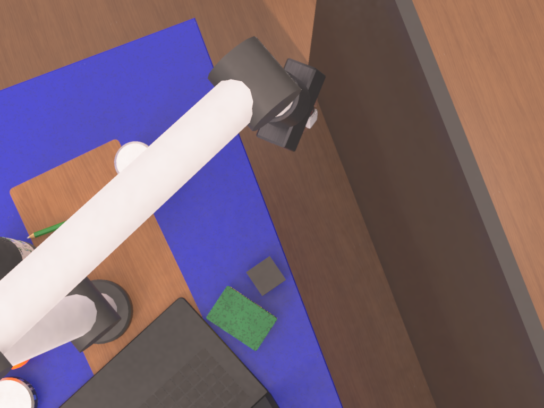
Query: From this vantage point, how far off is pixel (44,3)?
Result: 9.1 feet
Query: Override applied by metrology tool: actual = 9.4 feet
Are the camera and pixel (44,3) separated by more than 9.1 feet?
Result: yep
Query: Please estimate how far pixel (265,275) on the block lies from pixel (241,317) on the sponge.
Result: 0.3 feet
